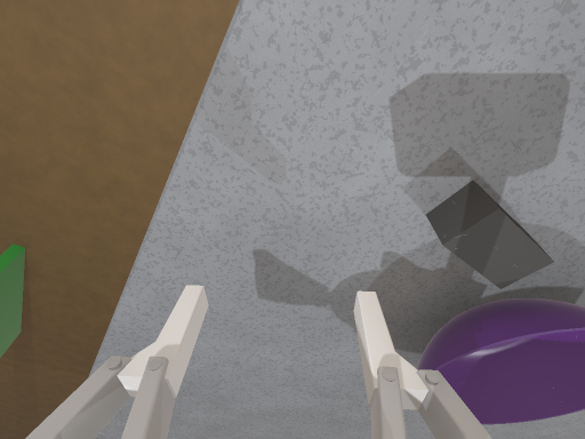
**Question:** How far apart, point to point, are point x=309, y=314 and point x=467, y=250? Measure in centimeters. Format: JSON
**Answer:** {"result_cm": 13.4}

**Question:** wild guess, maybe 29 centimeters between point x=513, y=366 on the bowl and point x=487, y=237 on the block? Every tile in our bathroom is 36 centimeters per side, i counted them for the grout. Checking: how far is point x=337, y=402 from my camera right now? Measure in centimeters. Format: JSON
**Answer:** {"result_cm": 36.6}

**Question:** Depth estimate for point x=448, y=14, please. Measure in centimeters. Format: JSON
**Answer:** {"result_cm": 11.5}

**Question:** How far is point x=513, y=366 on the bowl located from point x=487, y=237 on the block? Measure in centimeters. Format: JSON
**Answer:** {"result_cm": 20}

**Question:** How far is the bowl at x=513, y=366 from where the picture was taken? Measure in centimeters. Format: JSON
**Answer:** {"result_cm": 27}

